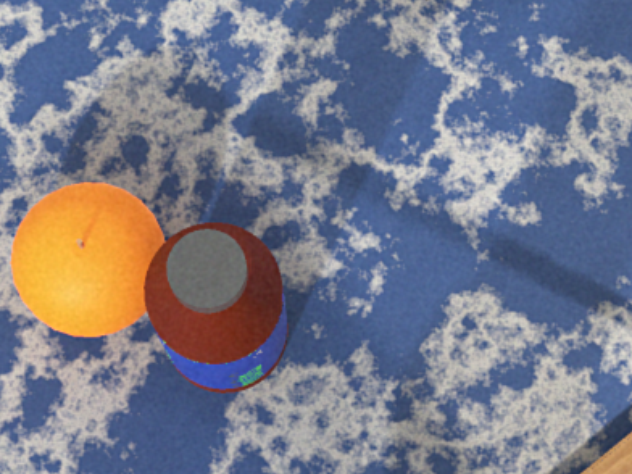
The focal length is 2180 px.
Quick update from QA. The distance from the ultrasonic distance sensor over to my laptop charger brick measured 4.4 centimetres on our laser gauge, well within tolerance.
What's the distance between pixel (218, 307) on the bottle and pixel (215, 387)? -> 13.9 centimetres
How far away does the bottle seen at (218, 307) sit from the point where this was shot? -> 82.1 centimetres
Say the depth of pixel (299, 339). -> 97.6 centimetres
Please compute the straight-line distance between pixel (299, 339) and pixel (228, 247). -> 16.1 centimetres
